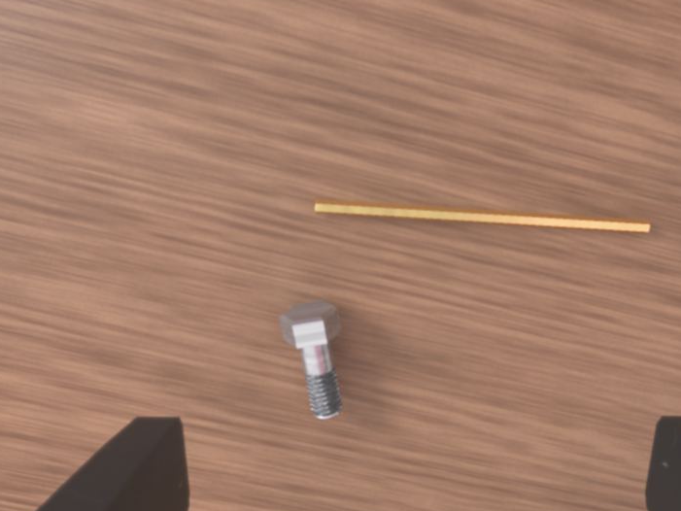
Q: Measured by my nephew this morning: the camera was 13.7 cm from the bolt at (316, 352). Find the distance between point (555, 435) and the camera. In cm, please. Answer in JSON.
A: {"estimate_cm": 15.6}
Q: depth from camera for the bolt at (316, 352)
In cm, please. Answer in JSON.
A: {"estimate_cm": 13.7}
